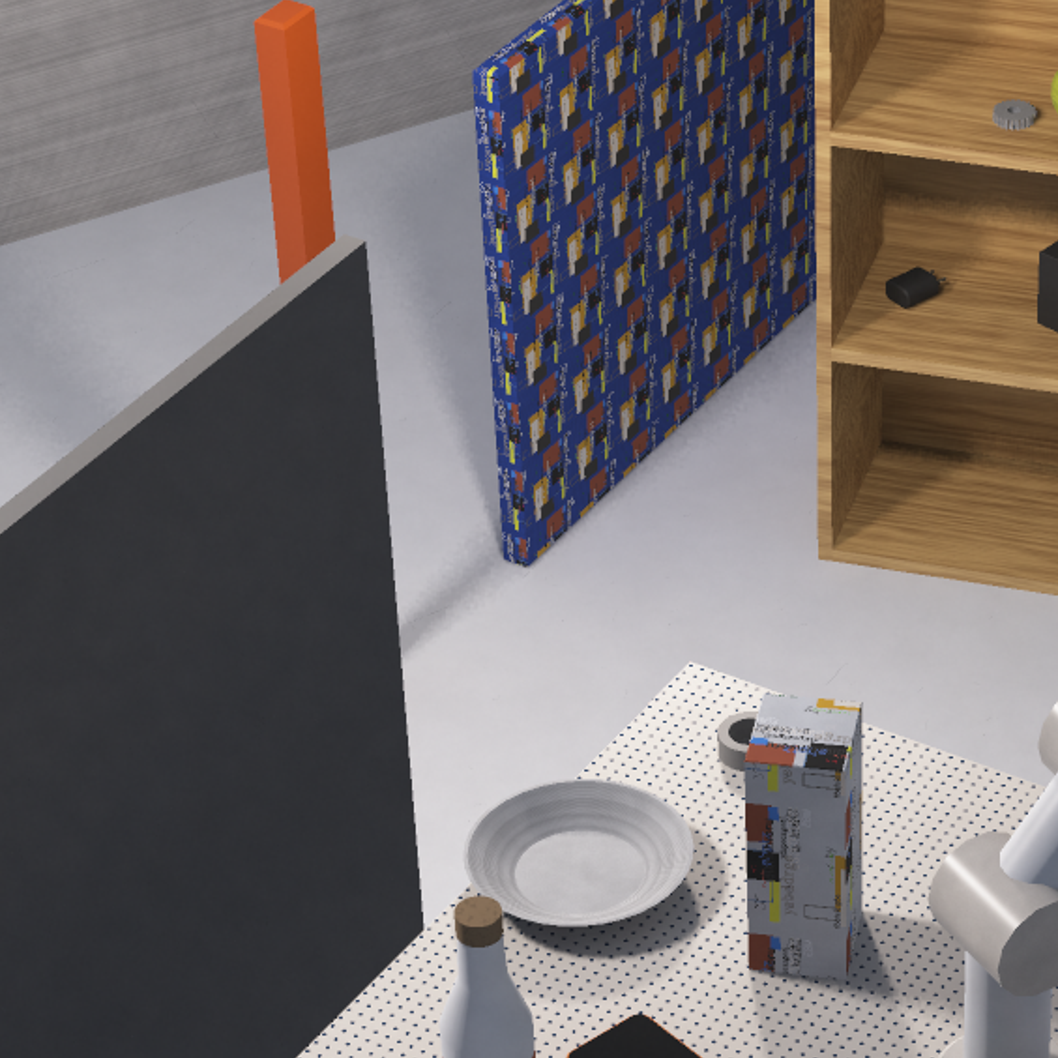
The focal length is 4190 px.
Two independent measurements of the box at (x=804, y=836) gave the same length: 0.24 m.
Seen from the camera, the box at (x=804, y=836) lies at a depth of 3.39 m.
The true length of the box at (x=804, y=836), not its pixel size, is 0.24 m.
